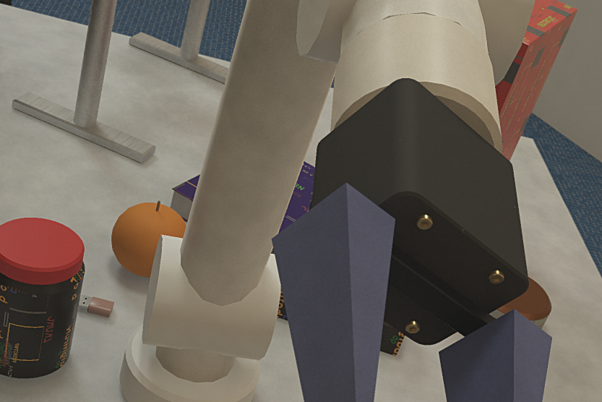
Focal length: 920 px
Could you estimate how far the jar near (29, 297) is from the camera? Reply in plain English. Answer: Its depth is about 64.7 cm.
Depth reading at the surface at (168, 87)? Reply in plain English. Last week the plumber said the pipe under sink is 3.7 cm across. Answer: Estimated at 118.1 cm.
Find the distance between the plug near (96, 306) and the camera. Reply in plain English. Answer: I'd estimate 77.3 cm.
